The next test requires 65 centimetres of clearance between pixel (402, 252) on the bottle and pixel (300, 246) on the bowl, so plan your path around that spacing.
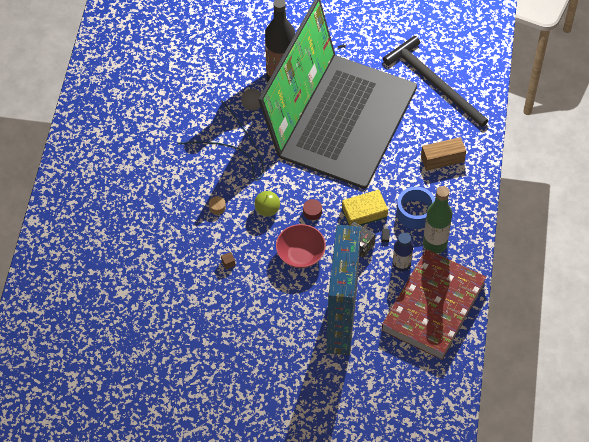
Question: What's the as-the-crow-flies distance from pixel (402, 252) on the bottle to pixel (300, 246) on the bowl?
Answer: roughly 26 centimetres

